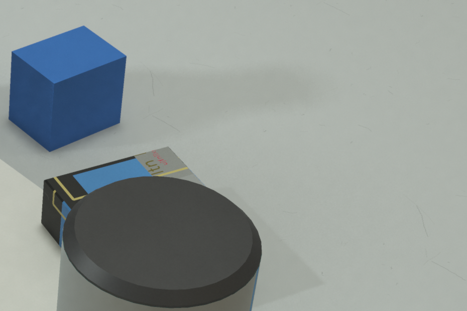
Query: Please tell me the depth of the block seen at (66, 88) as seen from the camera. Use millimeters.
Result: 754
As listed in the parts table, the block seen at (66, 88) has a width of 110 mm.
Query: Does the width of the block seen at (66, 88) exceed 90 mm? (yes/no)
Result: Yes.
